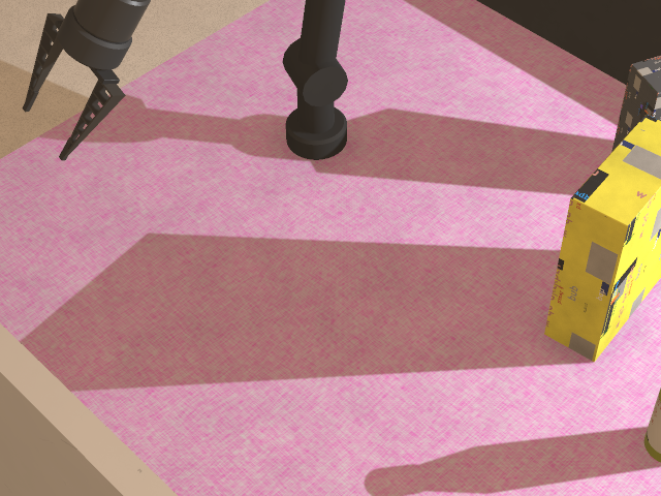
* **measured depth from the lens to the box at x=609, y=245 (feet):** 4.2
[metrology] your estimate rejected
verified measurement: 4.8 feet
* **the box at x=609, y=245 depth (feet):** 4.8
